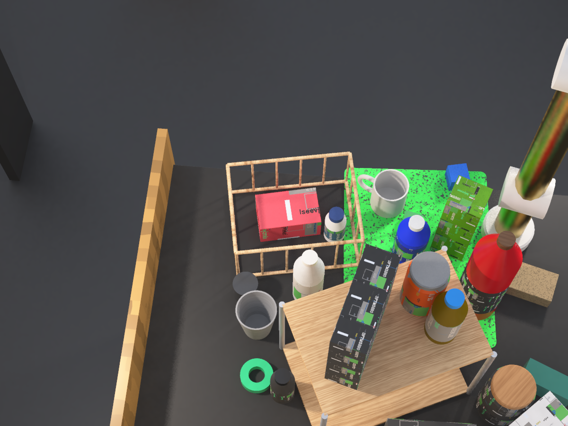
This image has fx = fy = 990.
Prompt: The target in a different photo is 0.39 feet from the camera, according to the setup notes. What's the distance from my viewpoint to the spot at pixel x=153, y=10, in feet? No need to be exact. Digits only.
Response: 11

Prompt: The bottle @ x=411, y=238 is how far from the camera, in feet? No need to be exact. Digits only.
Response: 6

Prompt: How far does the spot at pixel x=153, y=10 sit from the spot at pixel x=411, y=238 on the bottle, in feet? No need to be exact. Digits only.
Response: 6

